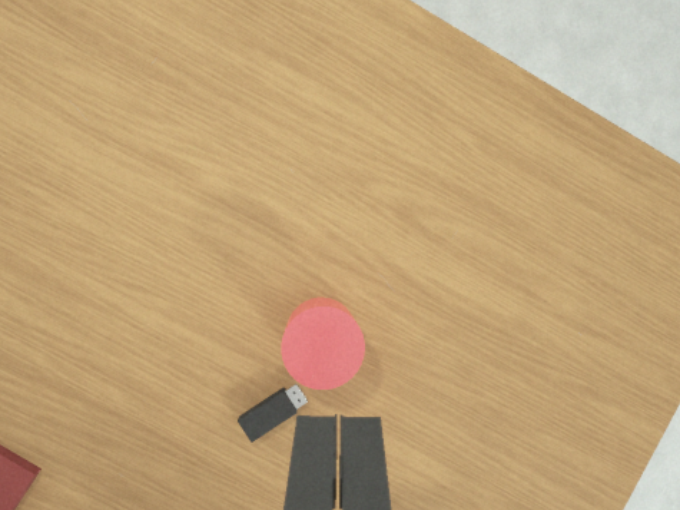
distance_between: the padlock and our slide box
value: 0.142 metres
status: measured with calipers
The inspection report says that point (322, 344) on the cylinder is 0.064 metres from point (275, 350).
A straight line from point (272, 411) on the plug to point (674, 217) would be 0.359 metres long.
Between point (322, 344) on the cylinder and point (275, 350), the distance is 0.064 metres.
